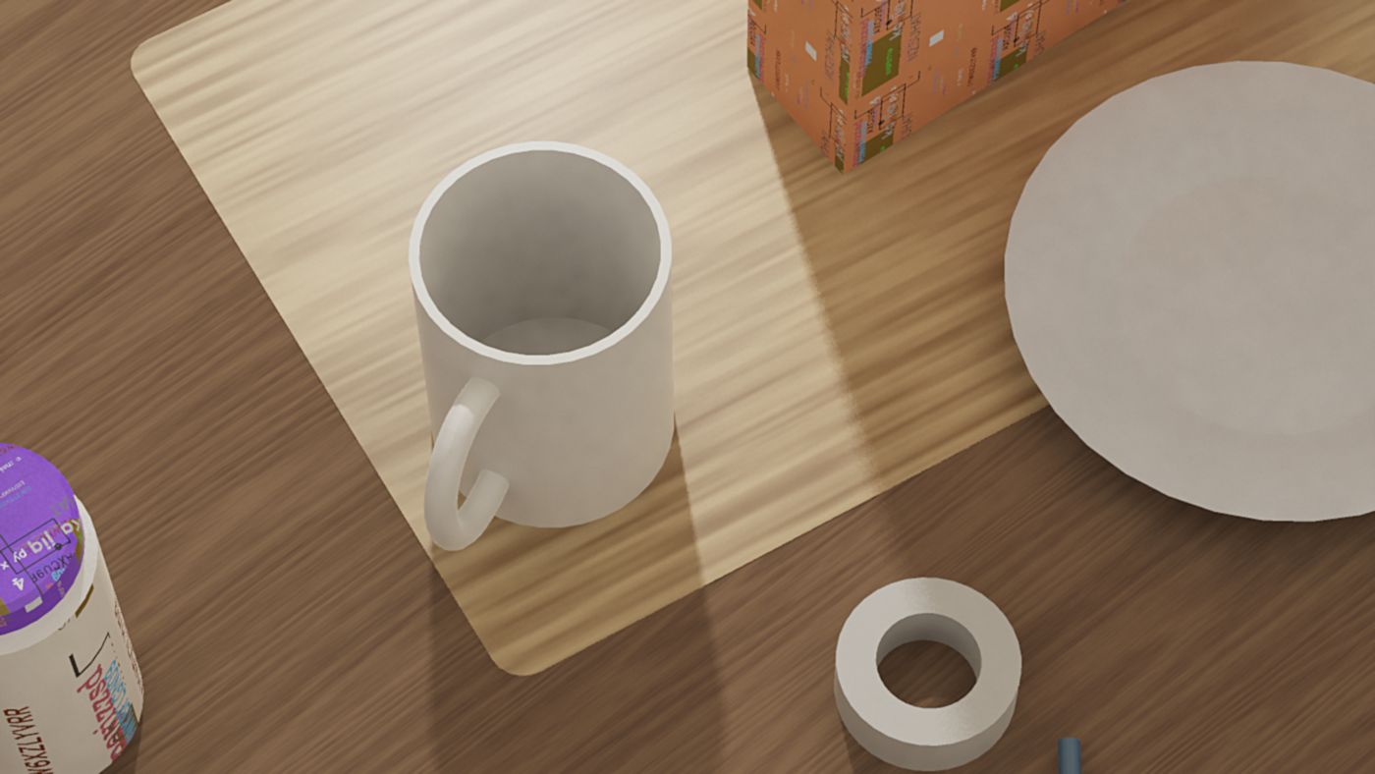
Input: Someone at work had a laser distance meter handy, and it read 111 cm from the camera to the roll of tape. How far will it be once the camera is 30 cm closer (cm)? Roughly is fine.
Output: 81 cm
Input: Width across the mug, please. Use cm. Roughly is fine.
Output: ~8 cm
